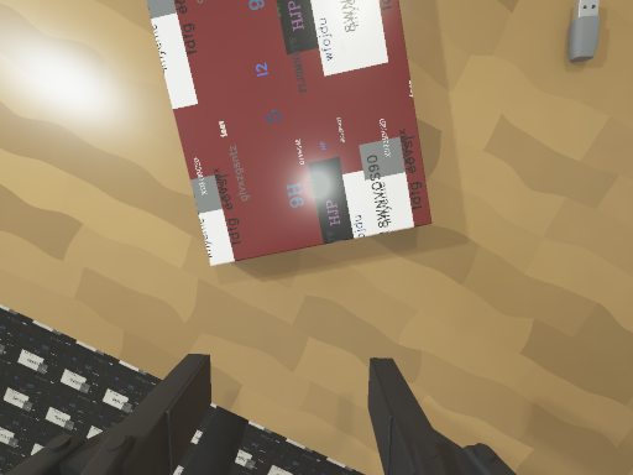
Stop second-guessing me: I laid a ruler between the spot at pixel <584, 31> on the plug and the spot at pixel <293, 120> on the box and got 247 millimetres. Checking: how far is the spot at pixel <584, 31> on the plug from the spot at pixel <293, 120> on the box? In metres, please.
0.247 m.

